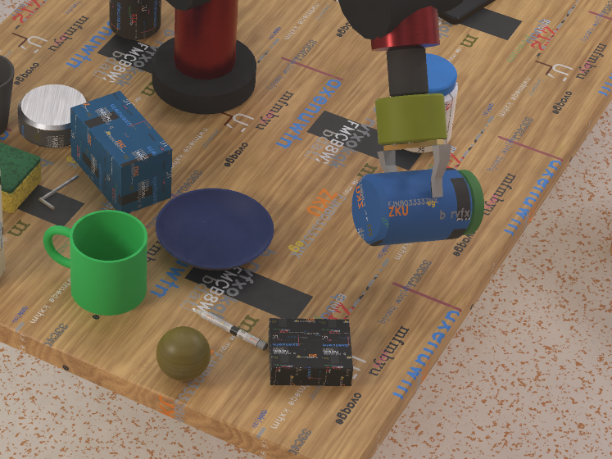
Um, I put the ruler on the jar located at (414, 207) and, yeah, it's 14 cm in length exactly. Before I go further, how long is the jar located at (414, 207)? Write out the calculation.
Actual size ~ 14.0 cm, as given
So the length is 14.0 cm.
